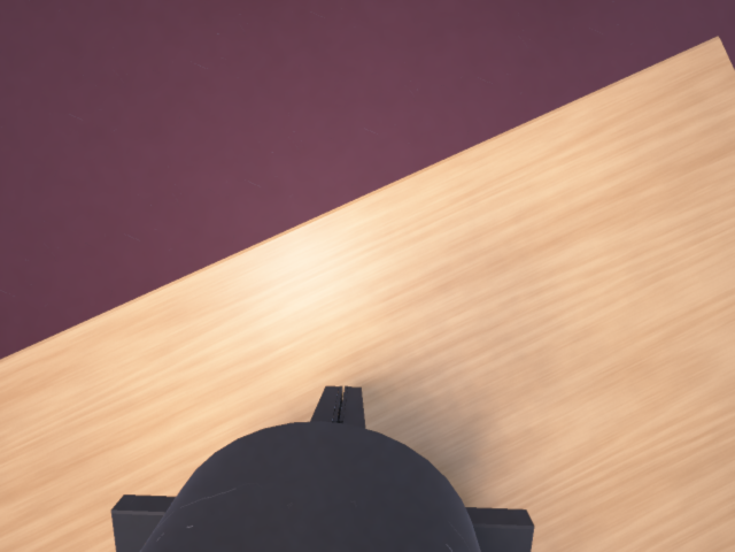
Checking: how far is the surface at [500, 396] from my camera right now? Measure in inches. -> The depth of the surface at [500, 396] is 8.1 inches.
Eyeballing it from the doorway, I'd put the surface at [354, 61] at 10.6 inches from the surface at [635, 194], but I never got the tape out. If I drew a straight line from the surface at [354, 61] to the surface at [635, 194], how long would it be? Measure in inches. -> The distance from the surface at [354, 61] to the surface at [635, 194] is 34.4 inches.
